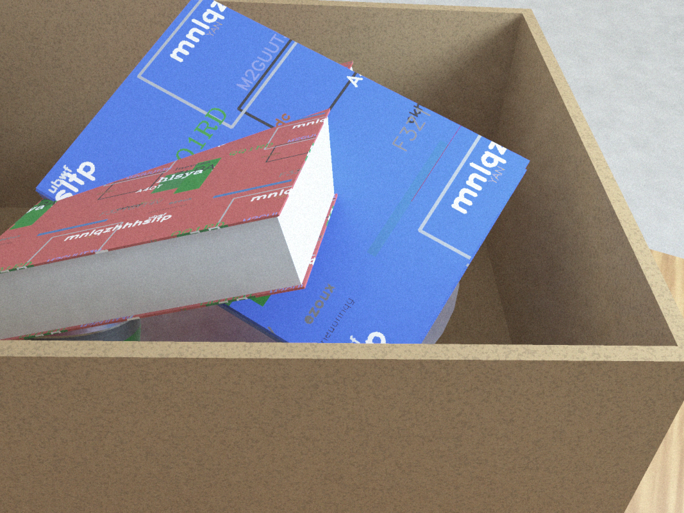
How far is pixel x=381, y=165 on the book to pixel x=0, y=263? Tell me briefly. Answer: They're about 18 cm apart.
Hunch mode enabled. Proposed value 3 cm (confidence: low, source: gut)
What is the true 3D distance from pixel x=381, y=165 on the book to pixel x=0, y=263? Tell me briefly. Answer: 18 cm or so.
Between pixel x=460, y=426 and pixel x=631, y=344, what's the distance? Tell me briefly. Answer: I get 9 cm.
